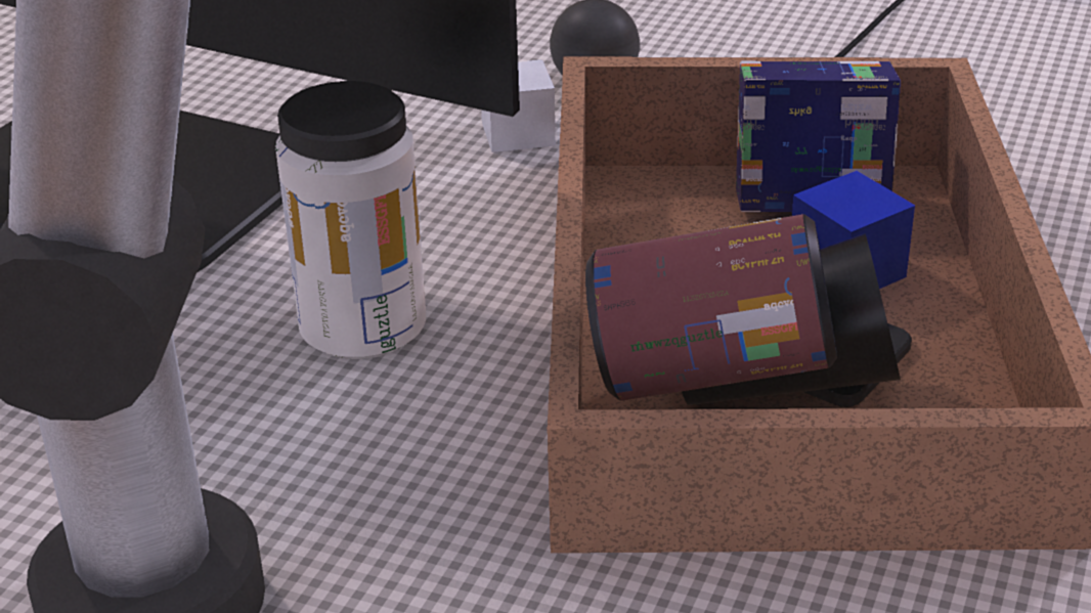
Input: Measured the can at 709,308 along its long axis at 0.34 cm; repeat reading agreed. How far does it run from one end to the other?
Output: It looks closer to 10.9 cm, so I'd double-check that 0.34 cm.
